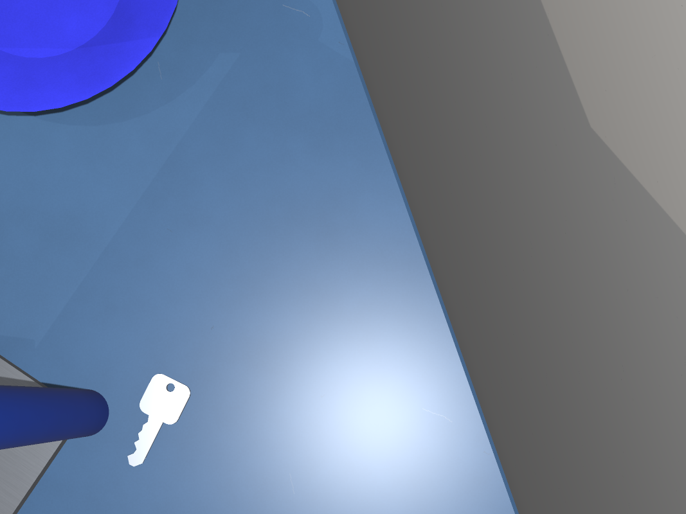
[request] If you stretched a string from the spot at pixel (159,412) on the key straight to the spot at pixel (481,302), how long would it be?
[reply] Approximately 672 millimetres
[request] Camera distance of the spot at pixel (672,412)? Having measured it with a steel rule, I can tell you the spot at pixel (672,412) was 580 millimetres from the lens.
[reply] 580 millimetres
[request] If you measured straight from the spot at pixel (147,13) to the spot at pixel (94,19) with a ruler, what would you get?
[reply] Approximately 30 millimetres
